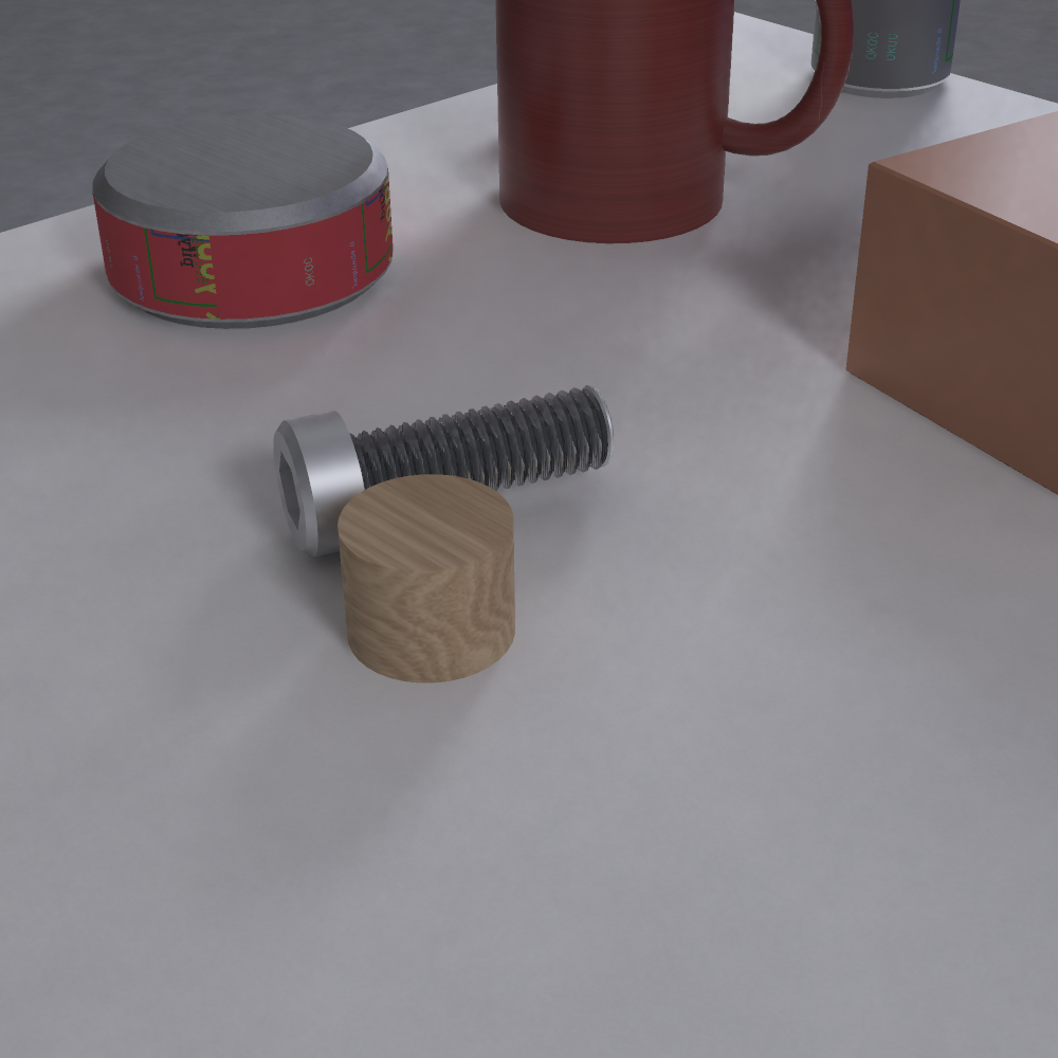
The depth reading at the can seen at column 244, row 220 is 44.2 cm.
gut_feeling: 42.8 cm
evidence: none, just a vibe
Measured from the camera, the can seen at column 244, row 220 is 44.2 cm away.
